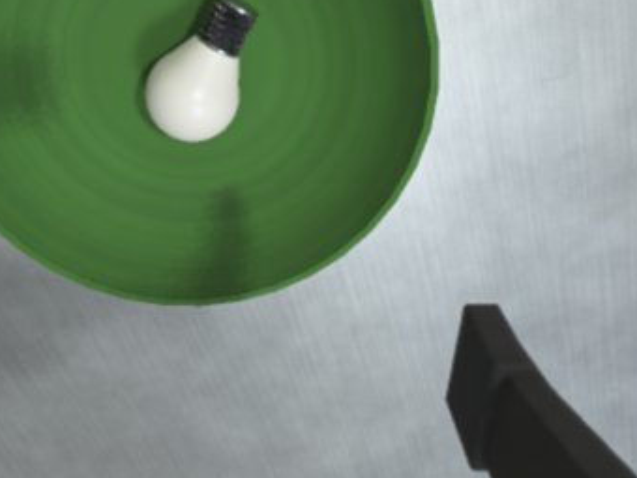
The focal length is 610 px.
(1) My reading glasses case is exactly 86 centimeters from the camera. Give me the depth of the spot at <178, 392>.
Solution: 32.5 centimeters.
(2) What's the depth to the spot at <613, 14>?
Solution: 24.2 centimeters.
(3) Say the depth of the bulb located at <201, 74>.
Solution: 20 centimeters.
